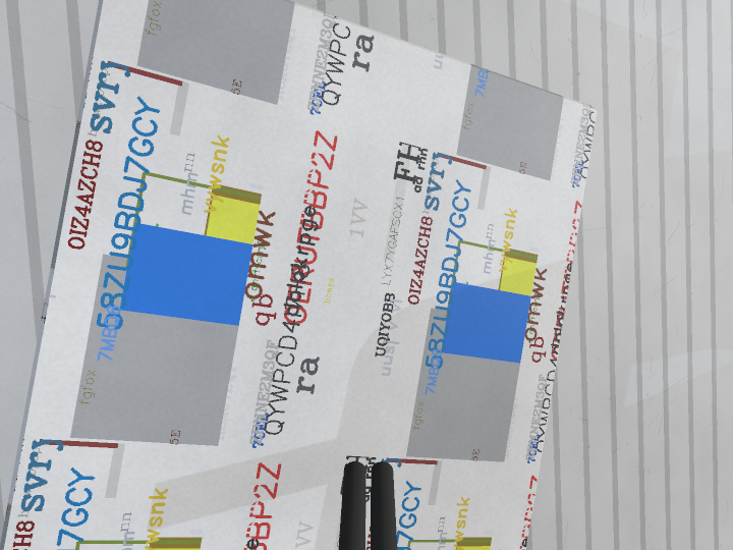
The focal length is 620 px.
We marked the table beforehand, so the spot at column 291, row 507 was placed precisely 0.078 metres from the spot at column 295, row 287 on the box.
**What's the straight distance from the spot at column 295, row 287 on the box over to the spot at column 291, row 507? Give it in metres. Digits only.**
0.078

